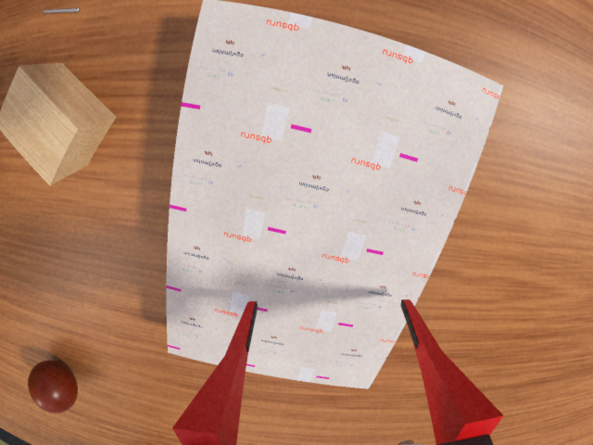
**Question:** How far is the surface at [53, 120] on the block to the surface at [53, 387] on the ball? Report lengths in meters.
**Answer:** 0.256

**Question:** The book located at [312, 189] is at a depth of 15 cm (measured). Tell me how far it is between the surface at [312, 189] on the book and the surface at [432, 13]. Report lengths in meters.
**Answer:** 0.115

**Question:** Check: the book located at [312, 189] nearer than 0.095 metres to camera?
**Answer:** No.

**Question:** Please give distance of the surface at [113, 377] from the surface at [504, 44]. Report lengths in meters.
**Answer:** 0.412

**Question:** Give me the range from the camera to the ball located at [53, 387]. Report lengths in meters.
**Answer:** 0.23

